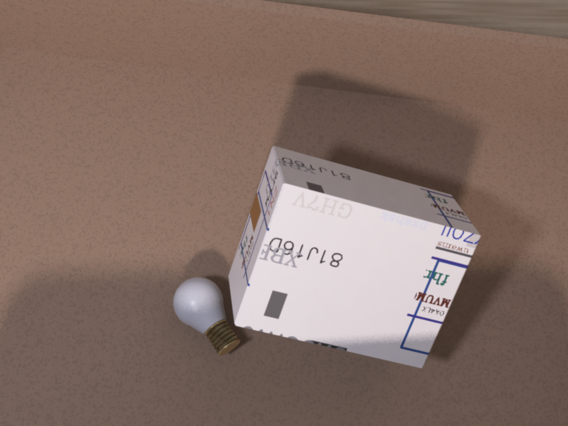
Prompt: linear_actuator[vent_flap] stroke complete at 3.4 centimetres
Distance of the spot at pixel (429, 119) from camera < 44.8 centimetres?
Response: no

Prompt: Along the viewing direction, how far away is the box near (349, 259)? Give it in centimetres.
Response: 43.3

